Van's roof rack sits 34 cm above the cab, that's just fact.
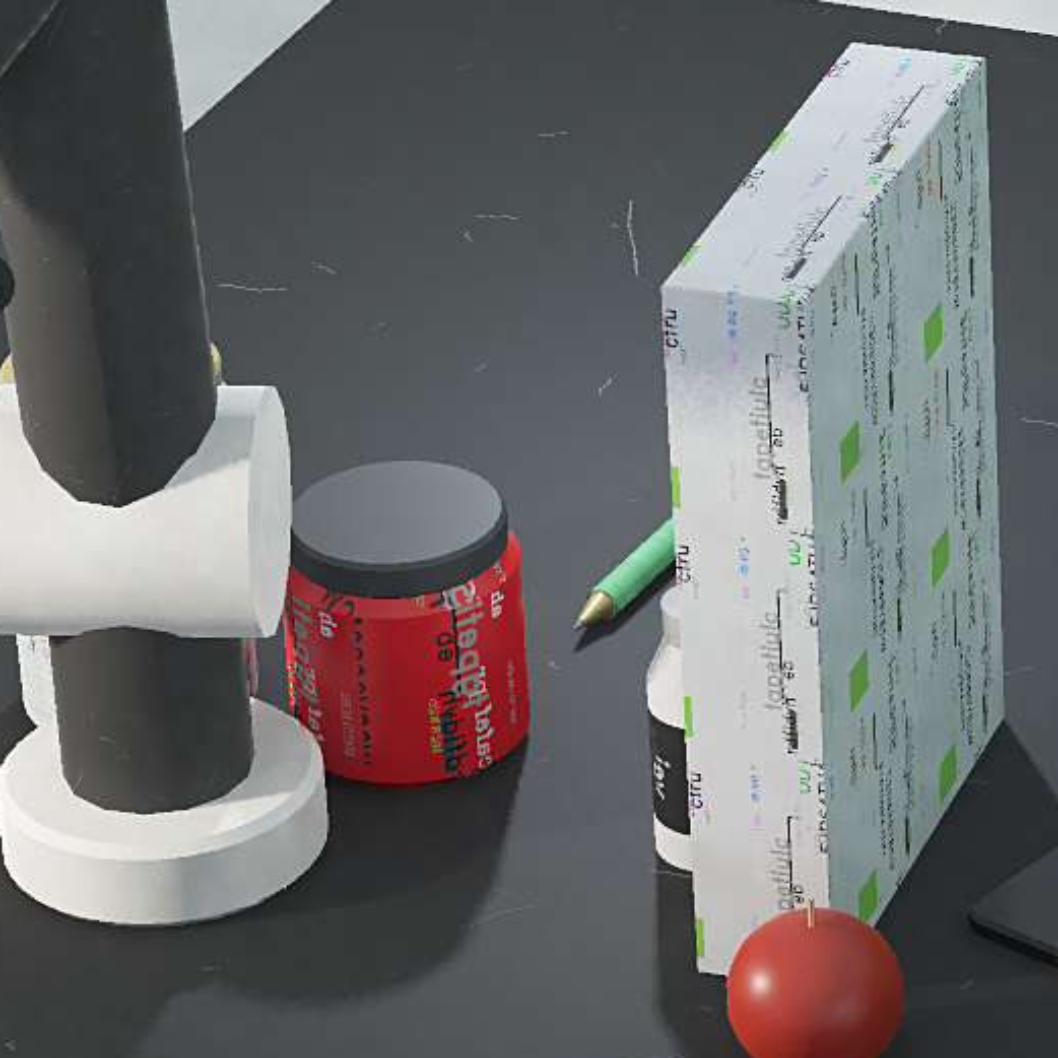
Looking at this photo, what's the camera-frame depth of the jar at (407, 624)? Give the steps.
Actual size ≈ 8.9 cm
Edges: (284, 632), (523, 616)
Size in pixels = √((523 − 284)² + (632 − 616)²) = 240 px
Focal length ≈ 7070 px
Depth = focal length × actual size / size in pixels = 7070 × 8.9 / 240 = 262.2 cm
